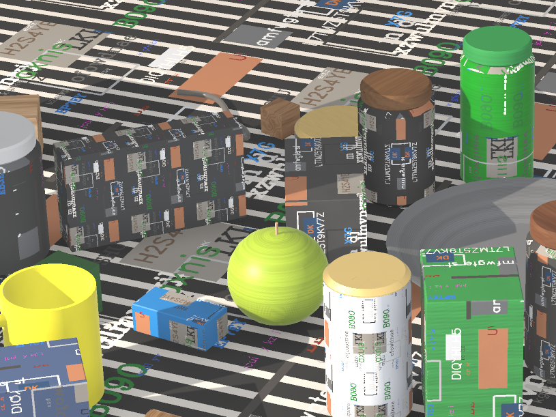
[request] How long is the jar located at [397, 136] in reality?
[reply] Probably 0.12 m.
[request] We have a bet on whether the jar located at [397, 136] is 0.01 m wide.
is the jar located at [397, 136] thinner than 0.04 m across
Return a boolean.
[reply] false
